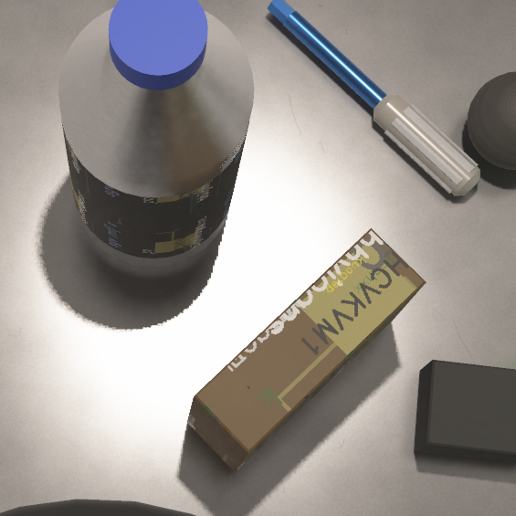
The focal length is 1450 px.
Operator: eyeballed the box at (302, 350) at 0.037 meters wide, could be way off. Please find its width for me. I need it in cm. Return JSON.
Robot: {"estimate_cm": 2.8}
